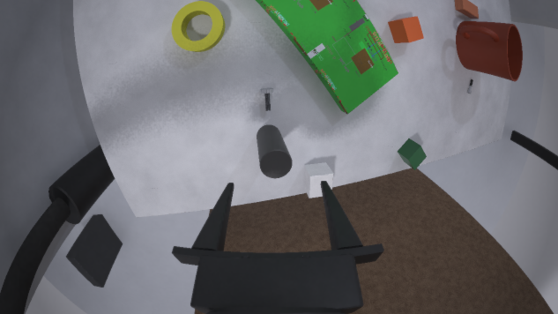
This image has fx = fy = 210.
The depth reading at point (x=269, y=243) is 0.557 meters.
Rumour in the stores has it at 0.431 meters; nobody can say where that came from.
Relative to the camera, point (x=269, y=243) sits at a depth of 0.557 meters.
